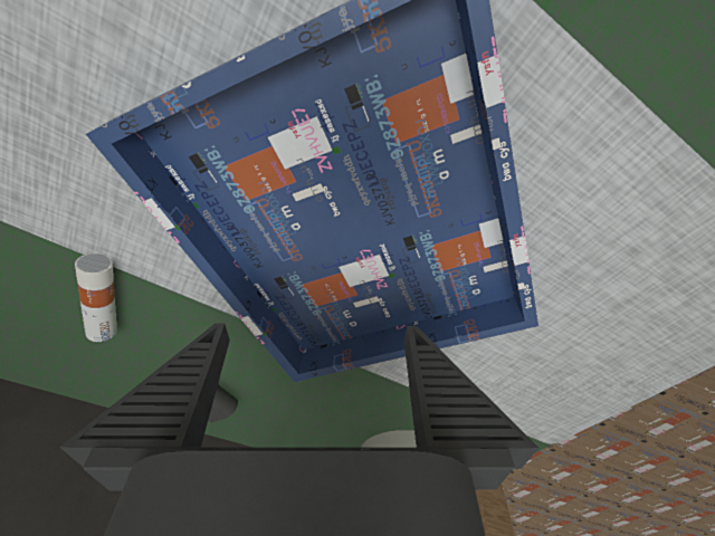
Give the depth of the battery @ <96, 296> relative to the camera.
~0.228 m
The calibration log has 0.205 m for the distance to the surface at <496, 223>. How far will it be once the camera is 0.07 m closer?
0.135 m
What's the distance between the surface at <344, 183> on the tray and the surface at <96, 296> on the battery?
~0.169 m
